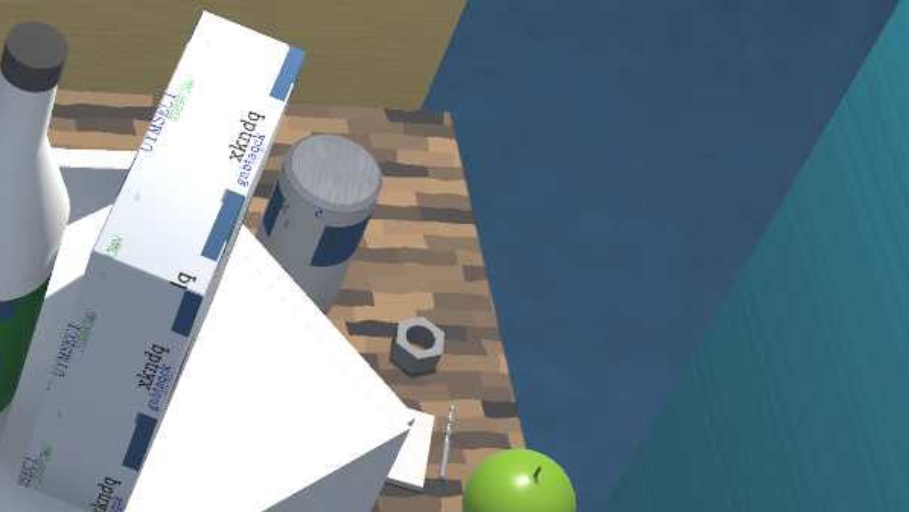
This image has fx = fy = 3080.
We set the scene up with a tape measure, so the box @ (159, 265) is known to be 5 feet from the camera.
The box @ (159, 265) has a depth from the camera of 5 feet.
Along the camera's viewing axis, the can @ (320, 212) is 6.5 feet out.
